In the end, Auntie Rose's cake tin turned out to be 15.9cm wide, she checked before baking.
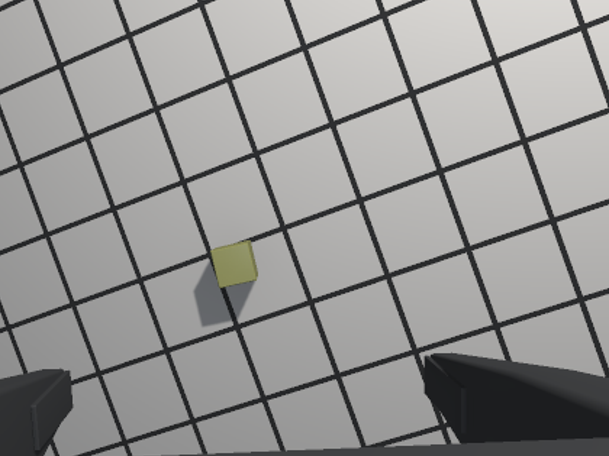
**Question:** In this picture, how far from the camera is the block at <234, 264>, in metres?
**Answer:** 0.209 m

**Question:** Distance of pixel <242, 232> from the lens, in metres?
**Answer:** 0.23 m

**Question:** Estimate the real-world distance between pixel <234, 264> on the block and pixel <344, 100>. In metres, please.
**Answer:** 0.113 m

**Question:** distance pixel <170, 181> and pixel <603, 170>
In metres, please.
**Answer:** 0.242 m

